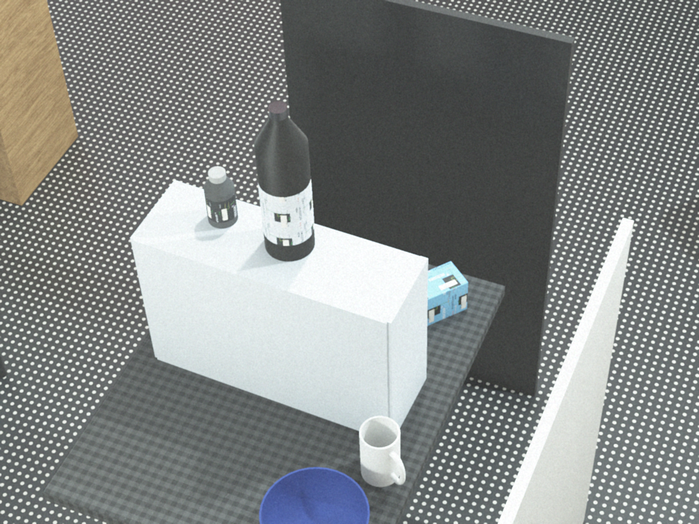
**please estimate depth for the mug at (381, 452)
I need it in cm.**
241 cm

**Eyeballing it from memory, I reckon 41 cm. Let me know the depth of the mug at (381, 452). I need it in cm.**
241 cm

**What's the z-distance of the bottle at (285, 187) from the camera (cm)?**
229 cm

